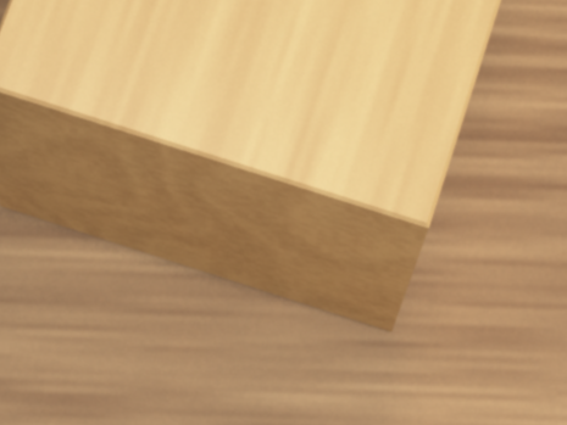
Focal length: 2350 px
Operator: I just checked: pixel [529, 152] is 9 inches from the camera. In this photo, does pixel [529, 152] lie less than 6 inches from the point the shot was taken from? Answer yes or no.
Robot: No.
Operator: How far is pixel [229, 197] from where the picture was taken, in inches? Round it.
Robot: 8
